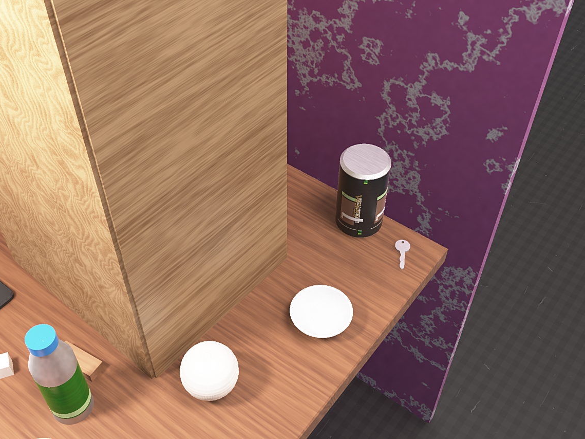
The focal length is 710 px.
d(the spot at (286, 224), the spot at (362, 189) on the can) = 10.7cm
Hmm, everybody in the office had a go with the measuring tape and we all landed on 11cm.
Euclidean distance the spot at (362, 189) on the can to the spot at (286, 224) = 11cm
